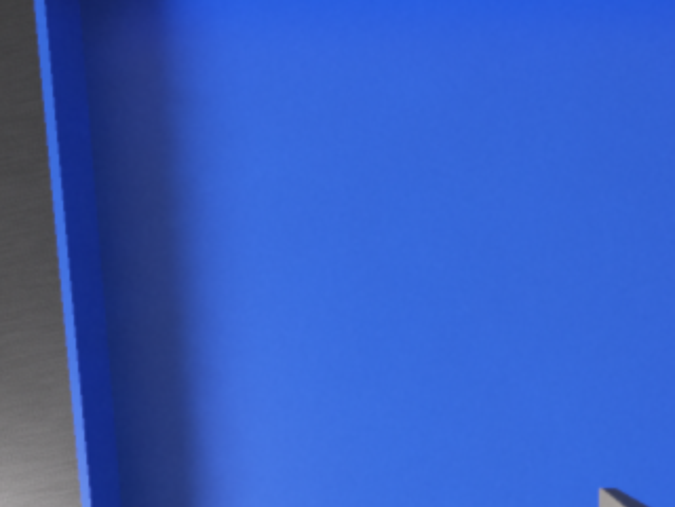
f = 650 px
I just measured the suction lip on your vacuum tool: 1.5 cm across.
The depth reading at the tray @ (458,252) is 27.3 cm.
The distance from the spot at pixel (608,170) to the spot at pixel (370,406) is 14.1 cm.
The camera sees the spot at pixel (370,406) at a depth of 27.6 cm.
